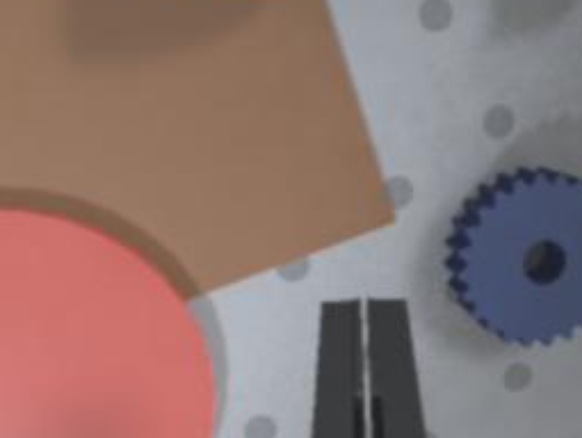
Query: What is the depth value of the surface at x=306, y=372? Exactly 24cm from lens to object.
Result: 24cm
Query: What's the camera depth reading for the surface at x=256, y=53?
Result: 21cm
